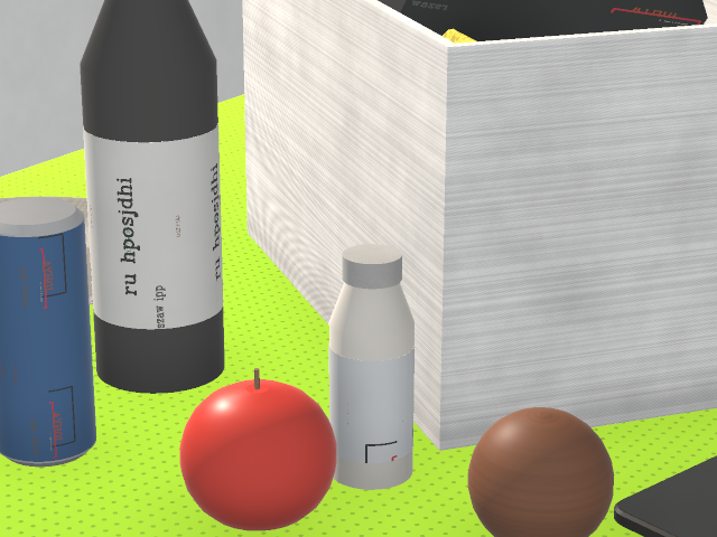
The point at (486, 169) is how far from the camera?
879 millimetres
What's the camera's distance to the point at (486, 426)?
931 millimetres
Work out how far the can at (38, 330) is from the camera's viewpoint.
876 millimetres
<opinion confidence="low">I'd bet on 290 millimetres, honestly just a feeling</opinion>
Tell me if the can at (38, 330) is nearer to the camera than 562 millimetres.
No
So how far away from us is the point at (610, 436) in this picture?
942 millimetres
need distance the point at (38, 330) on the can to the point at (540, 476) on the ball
269 millimetres
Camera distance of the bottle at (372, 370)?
860 millimetres
